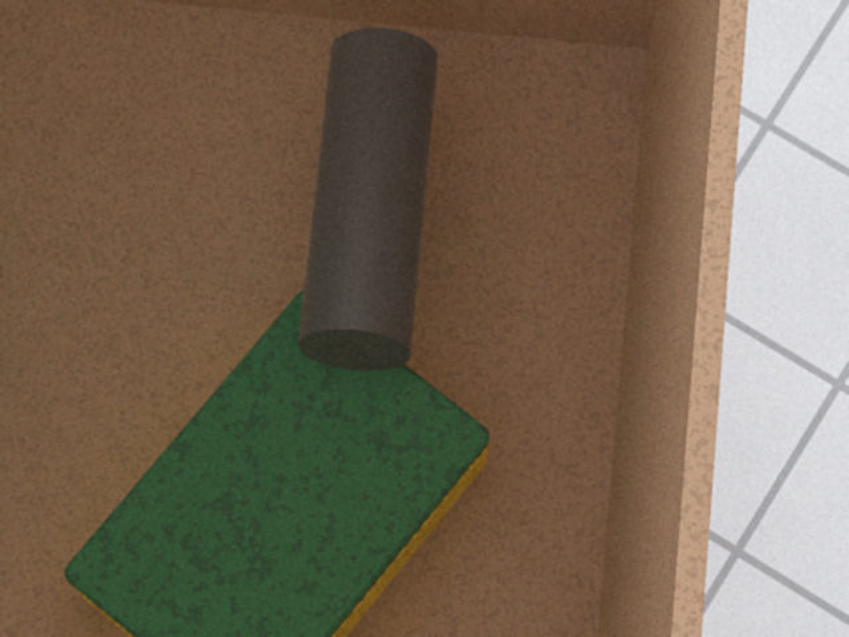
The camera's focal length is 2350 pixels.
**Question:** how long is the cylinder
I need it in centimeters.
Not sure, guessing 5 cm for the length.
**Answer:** 8.6

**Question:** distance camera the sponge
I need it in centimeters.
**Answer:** 57.4

